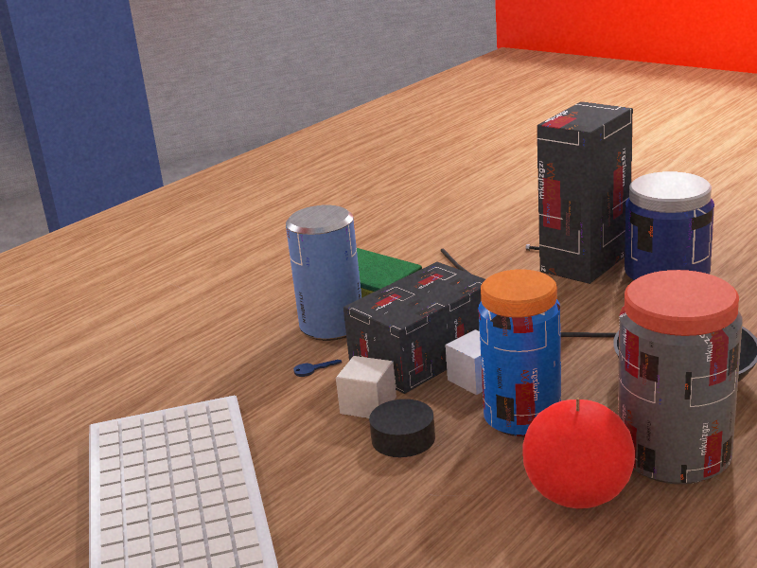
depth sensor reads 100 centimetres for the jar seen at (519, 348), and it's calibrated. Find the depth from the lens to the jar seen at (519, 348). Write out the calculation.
Distance = 100.0 cm (your figure)
There's nothing to calculate: the depth is 100.0 cm.
